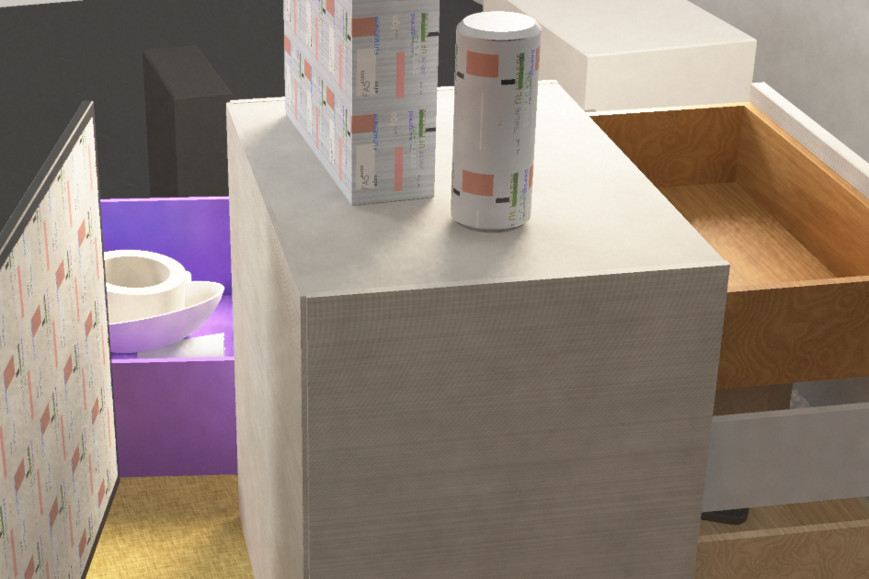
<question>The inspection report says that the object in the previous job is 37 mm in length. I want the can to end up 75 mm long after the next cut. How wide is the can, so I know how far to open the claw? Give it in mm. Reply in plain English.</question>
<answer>52 mm, roughly.</answer>
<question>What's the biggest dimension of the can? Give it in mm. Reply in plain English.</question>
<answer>Roughly 140 mm at its longest.</answer>
